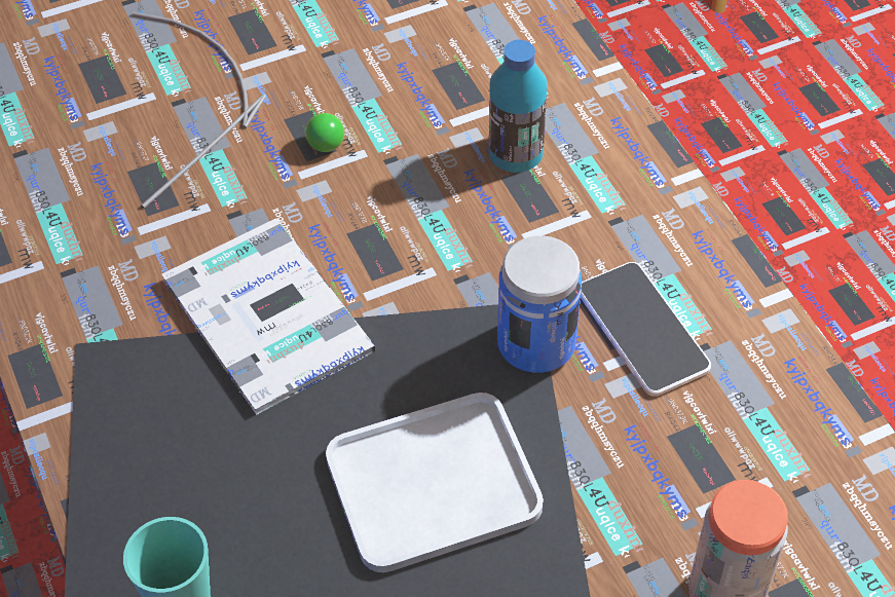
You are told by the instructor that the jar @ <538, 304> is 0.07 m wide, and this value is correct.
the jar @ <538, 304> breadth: 0.07 m
